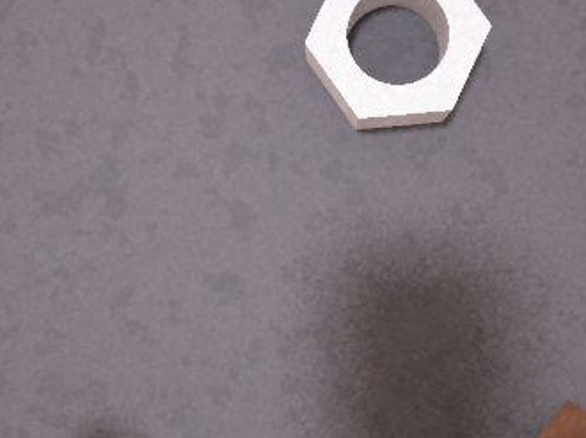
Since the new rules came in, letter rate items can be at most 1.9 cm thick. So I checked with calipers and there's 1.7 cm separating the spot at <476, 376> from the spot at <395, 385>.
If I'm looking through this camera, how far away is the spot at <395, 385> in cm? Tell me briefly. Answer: 20.3 cm.
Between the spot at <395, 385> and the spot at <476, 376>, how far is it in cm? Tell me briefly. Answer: 1.7 cm
